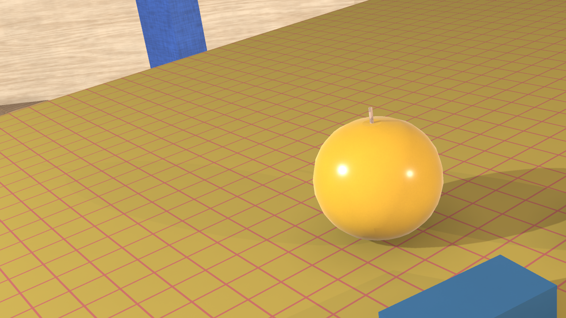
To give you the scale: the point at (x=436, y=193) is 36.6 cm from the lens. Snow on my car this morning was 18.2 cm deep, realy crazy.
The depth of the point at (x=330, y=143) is 37.2 cm.
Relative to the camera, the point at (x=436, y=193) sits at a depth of 36.6 cm.
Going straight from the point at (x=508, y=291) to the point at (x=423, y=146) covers 9.2 cm.
